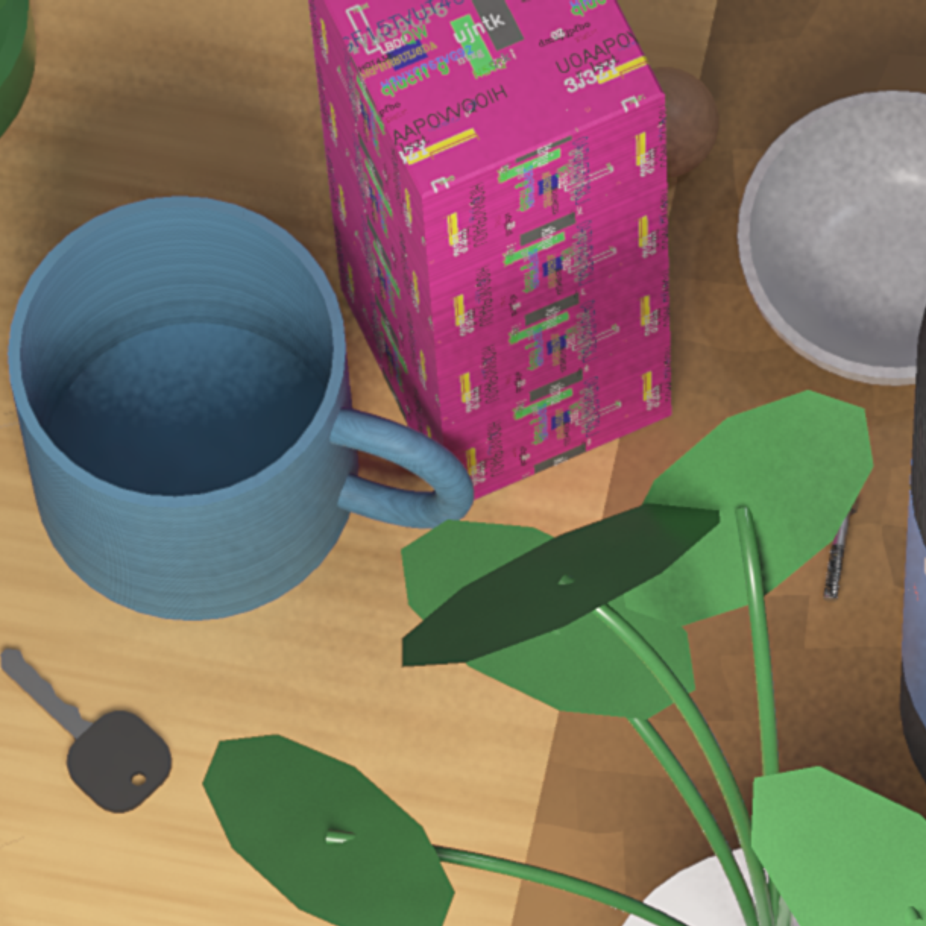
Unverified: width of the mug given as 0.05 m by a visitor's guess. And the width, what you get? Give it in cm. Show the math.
Depth: about 218.9 cm
Edges: (31, 476), (344, 339)
Apparent size = sqrt((344 - 31)^2 + (476 - 339)^2) = 342 px
Focal length: about 8420 px
Real size = depth * apparent size / focal length = 218.9 * 342 / 8420 = 8.9 cm
